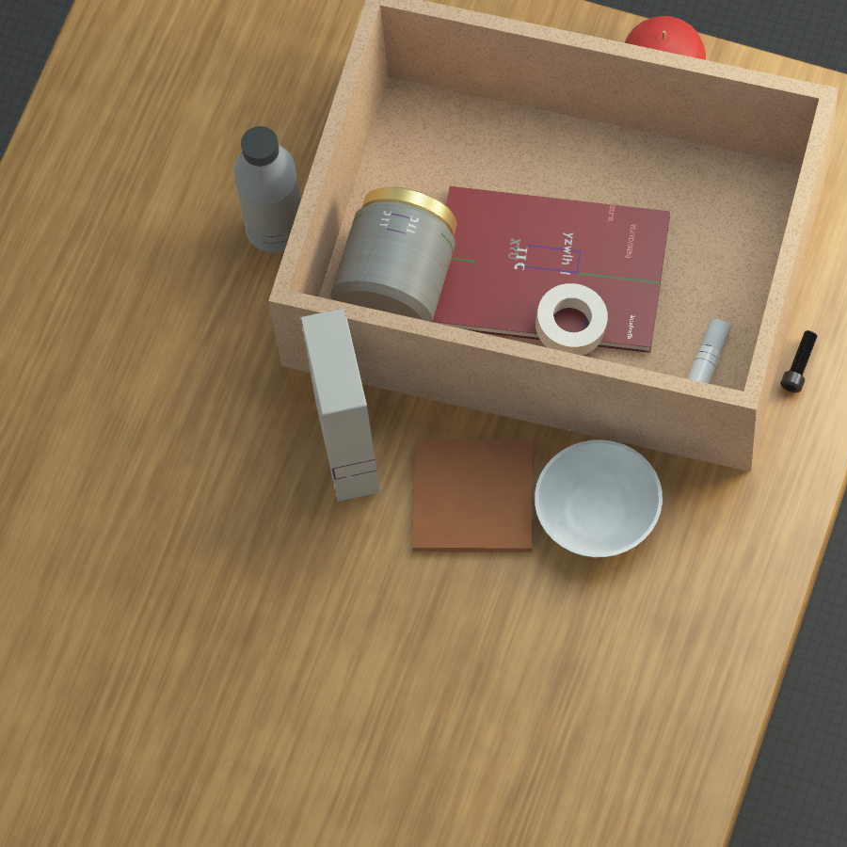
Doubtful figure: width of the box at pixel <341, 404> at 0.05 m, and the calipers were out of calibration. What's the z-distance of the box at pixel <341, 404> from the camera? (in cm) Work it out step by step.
True span ≈ 3.7 cm
Edge pixels: (317, 409), (364, 399)
Apparent span = √((364 - 317)² + (409 - 399)²) = 48 px
Focal length ≈ 3520 px
Depth = focal length × true span / apparent span = 3520 × 3.7 / 48 = 271.3 cm
